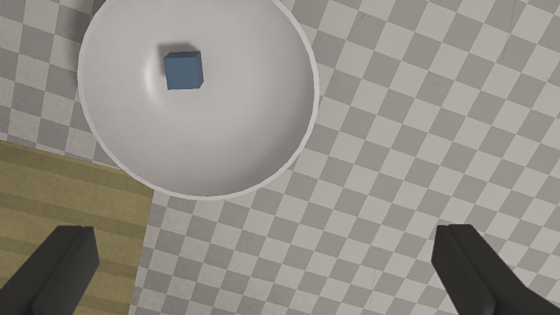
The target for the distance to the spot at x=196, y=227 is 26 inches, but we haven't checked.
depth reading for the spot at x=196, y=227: 14 inches
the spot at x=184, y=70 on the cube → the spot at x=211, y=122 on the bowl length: 2 inches
